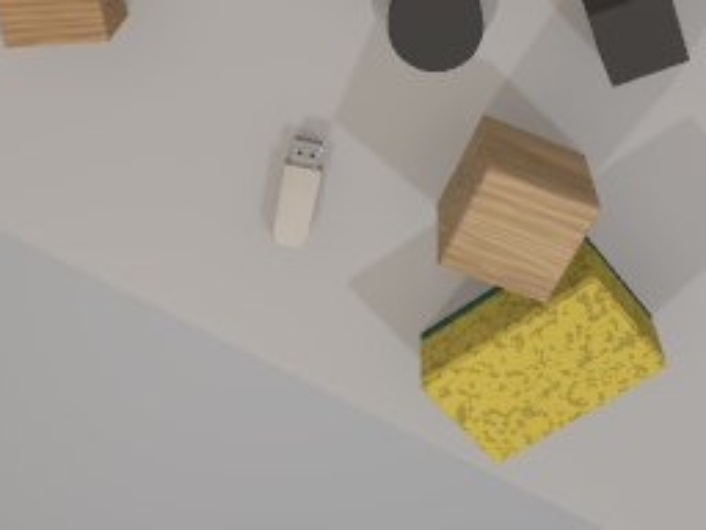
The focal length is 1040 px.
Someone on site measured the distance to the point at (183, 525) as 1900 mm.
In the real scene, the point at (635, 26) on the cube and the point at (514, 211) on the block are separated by 104 mm, point to point.
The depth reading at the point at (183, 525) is 1900 mm.
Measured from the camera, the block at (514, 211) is 492 mm away.
